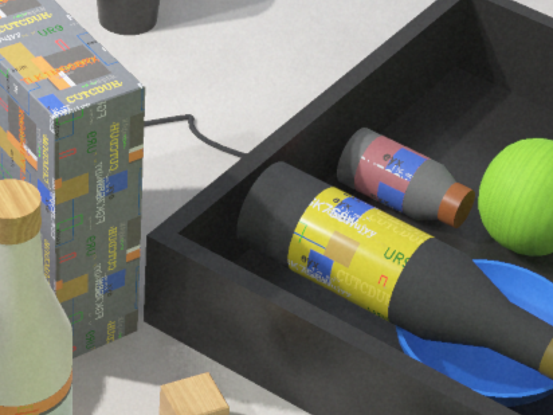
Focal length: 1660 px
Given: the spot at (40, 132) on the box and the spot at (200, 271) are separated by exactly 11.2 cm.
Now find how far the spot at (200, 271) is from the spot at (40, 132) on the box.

11.2 cm

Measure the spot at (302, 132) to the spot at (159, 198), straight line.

9.4 cm

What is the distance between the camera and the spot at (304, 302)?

78.6 cm

